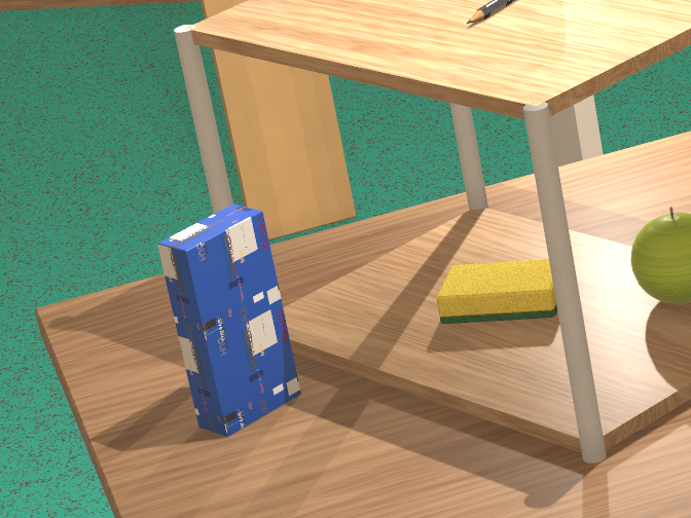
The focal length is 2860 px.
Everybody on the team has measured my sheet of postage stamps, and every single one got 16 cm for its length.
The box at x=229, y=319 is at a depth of 241 cm.
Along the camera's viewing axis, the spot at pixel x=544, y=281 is 250 cm out.
